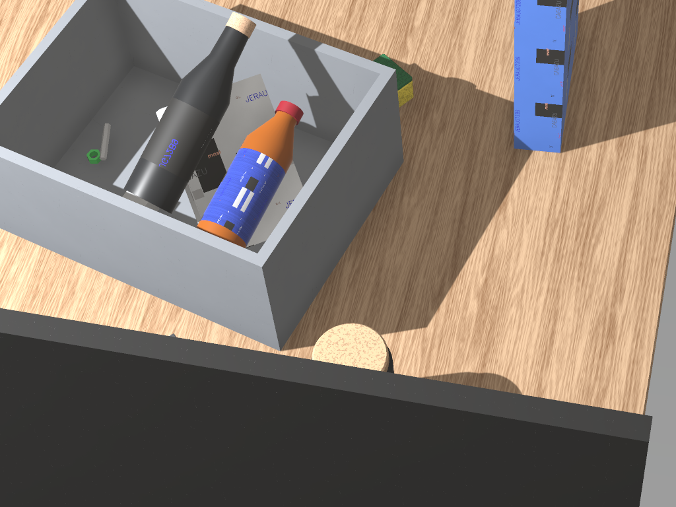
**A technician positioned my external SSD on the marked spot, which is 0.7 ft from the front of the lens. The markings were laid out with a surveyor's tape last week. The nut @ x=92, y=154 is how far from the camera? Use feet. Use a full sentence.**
Relative to the camera, the nut @ x=92, y=154 sits at a depth of 6.7 ft.

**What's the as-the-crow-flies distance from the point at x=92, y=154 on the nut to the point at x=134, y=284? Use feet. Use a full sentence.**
The Euclidean distance from the point at x=92, y=154 on the nut to the point at x=134, y=284 measures 0.7 ft.

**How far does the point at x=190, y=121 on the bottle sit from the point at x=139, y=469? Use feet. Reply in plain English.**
Straight-line distance, the point at x=190, y=121 on the bottle to the point at x=139, y=469: 1.9 ft.

